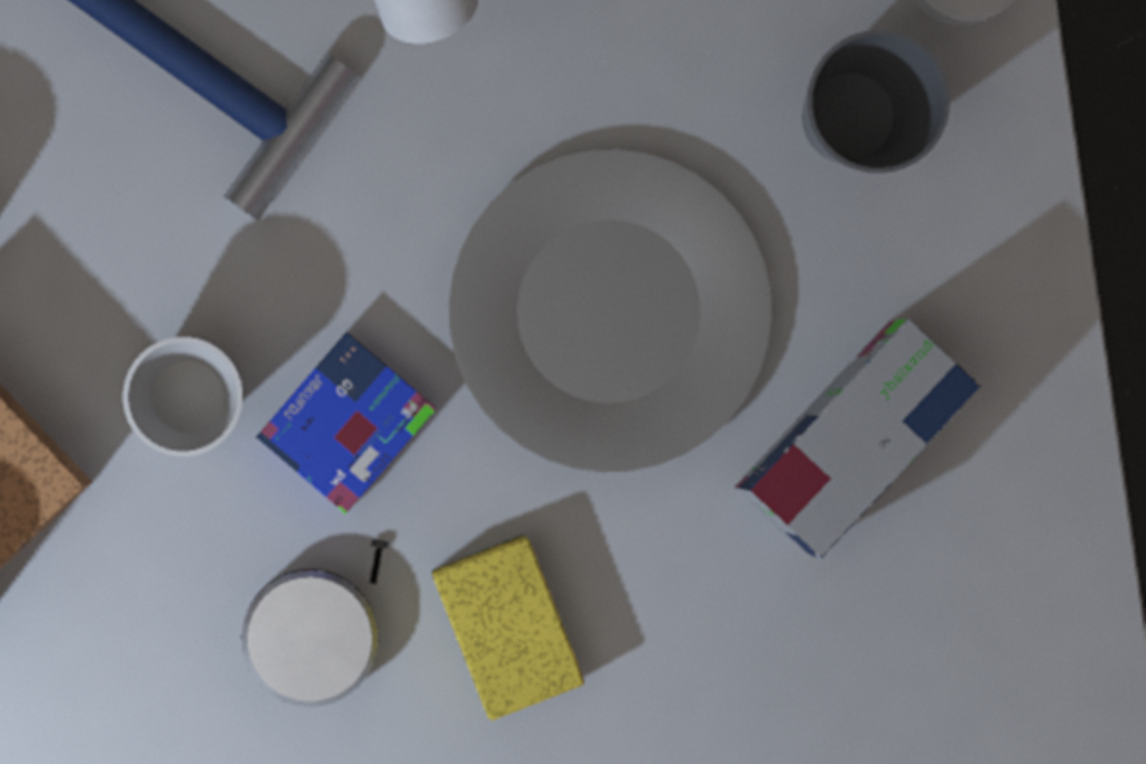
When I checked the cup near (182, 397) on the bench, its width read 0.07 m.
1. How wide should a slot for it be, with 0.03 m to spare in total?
0.1 m.
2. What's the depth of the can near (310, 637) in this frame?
Around 2.05 m.
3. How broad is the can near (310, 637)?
Around 0.08 m.
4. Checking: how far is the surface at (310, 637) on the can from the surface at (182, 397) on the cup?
Around 0.17 m.
